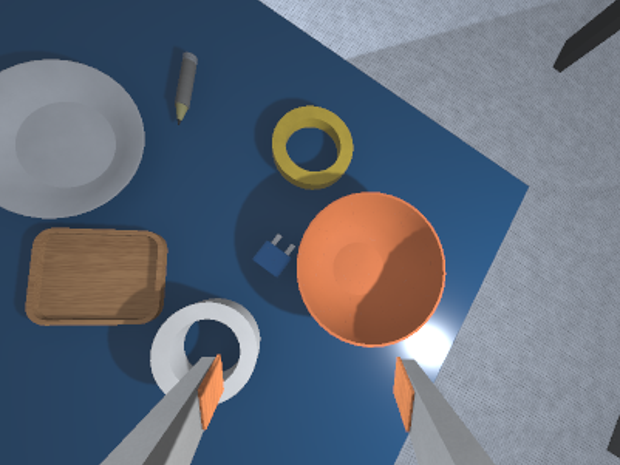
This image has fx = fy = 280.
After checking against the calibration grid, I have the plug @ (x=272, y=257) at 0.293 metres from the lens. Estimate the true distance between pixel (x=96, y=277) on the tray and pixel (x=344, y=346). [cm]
26.6 centimeters.
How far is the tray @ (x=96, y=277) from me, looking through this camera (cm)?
29.1 centimeters.
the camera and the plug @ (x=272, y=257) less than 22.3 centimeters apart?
Nope.
